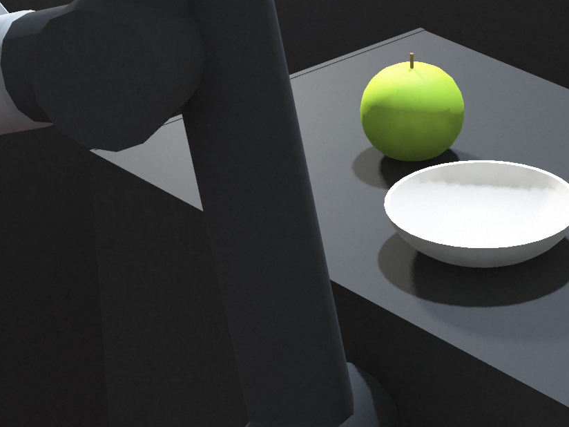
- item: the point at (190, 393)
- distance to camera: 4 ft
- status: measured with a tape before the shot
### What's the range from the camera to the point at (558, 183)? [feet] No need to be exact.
4

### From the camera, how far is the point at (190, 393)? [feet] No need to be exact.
4

